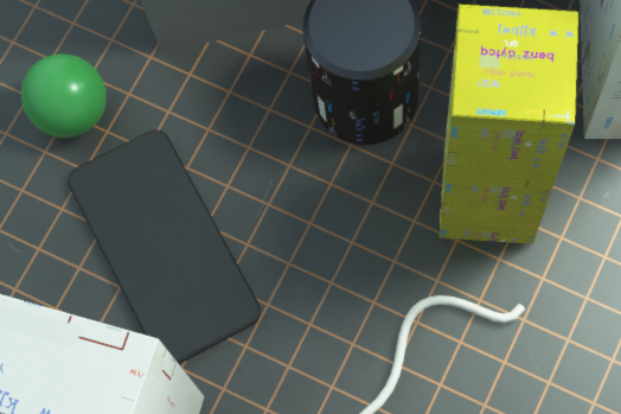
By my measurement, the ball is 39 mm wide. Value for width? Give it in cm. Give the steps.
True size = 3.9 cm (as stated)
There's nothing to calculate: the width is 3.9 cm.
